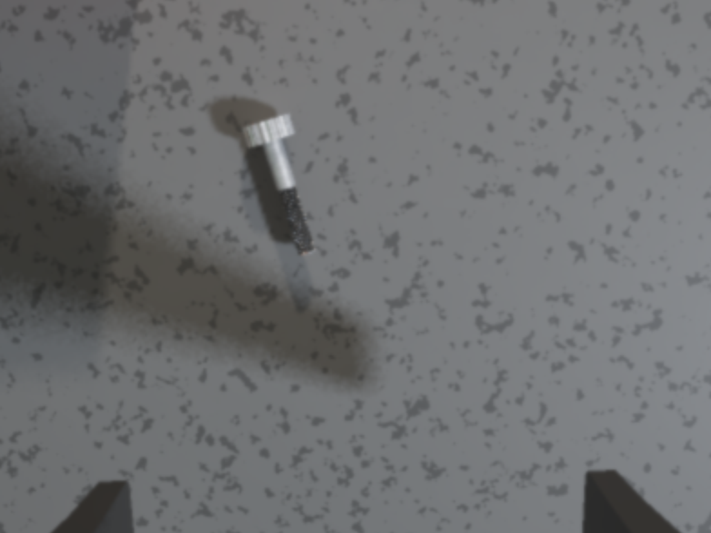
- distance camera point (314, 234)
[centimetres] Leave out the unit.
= 18.3
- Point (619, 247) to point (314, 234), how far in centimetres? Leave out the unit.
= 6.3
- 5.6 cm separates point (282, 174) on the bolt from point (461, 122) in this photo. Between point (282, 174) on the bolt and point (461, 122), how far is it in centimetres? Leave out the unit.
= 5.6
